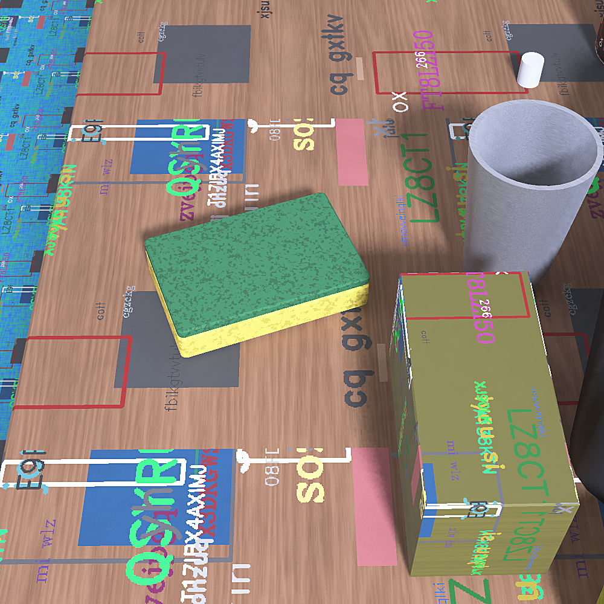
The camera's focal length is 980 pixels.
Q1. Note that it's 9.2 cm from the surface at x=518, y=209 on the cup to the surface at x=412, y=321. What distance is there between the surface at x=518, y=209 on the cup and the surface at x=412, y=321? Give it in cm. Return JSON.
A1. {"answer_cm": 9.2}

